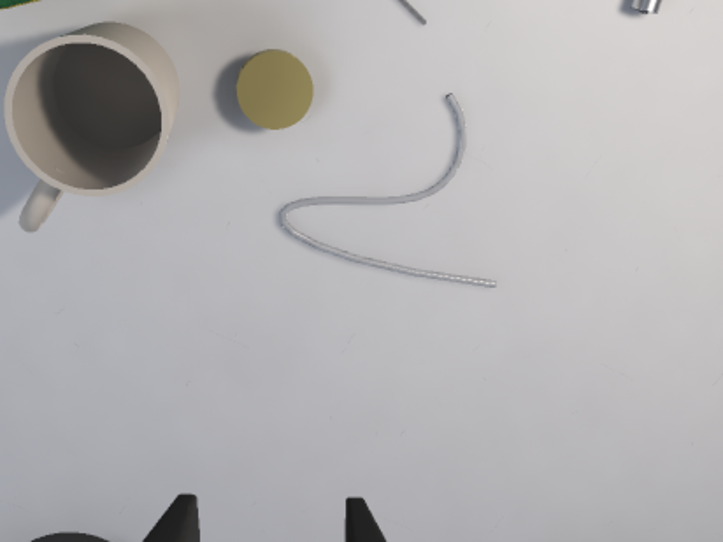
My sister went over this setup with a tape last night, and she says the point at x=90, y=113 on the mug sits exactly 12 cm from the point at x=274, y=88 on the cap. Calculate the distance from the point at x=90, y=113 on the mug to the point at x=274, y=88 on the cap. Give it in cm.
The direct distance between the point at x=90, y=113 on the mug and the point at x=274, y=88 on the cap works out to 12cm.

